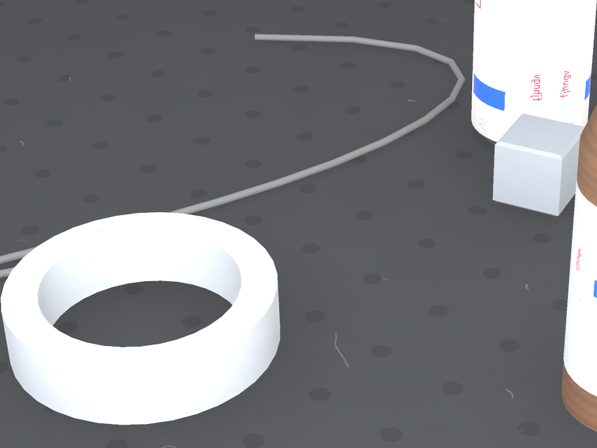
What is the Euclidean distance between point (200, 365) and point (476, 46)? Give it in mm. Roughly 226 mm.
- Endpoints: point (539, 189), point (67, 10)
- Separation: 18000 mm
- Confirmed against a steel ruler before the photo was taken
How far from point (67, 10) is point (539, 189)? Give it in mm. 18000 mm can't be right. It looks like about 321 mm.
